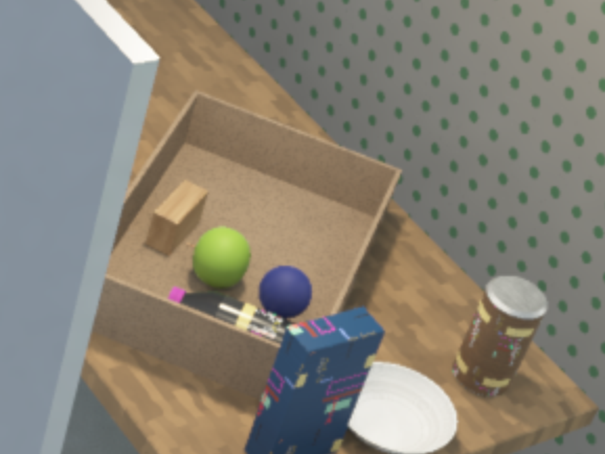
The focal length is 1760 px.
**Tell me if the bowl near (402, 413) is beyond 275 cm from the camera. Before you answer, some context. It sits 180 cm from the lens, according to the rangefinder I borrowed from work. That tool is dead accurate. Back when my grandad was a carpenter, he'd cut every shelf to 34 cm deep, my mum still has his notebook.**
no

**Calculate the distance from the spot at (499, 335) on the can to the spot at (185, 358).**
32 cm

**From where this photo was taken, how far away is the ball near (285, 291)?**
179 cm

